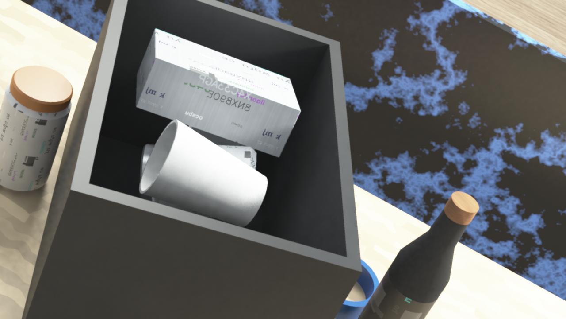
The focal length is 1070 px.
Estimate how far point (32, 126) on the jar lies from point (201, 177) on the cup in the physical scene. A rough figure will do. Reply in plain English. From point (201, 177) on the cup to point (32, 126) on the jar it is 22 centimetres.
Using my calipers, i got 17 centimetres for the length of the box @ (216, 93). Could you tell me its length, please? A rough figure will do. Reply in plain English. Along its longest axis, the box @ (216, 93) measures 17 centimetres.
